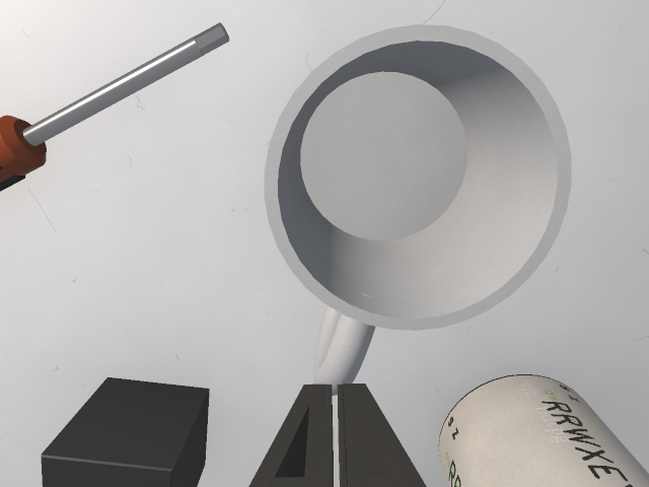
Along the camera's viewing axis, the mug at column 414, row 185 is 17.6cm out.
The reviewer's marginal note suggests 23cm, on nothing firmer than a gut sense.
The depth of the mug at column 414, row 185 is 17.6cm.
